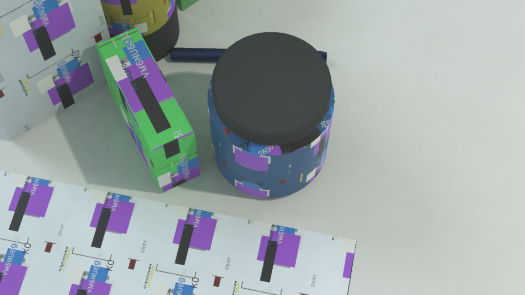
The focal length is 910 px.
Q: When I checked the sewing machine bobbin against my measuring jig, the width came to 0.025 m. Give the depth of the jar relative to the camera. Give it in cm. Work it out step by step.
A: True span ≈ 7.6 cm
Opposite edges: (209, 114), (332, 114)
Span in the image = 332 - 209 = 123 px
Distance = focal length * true span / span in the image = 910 * 7.6 / 123 = 56.2 cm
